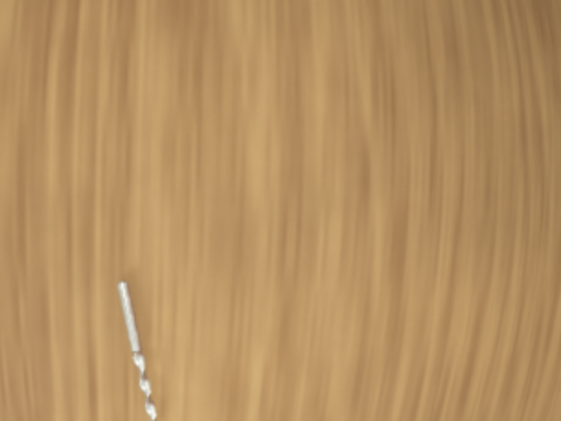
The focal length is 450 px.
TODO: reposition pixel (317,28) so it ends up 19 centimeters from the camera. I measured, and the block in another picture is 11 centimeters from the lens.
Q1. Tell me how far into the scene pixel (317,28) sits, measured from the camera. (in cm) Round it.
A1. 17 centimeters

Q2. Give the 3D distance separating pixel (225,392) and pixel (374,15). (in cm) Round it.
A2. 16 centimeters

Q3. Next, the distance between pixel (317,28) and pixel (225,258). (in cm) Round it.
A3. 10 centimeters

